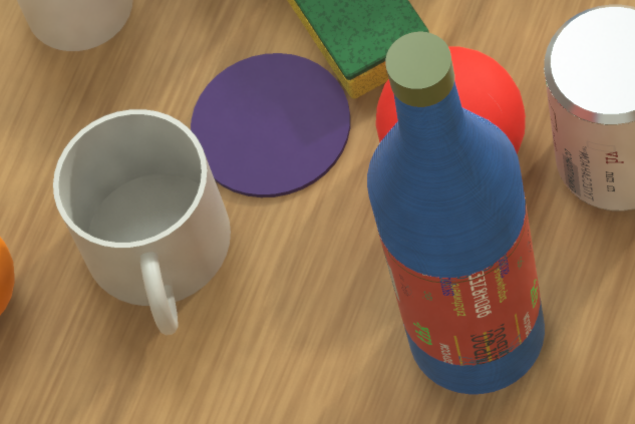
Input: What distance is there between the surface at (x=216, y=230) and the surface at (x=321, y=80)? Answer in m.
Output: 0.12 metres
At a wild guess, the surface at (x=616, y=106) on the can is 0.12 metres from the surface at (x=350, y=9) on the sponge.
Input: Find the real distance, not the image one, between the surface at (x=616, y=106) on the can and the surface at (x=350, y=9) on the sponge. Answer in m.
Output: 0.21 metres
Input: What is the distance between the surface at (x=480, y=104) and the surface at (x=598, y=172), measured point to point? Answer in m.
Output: 0.07 metres
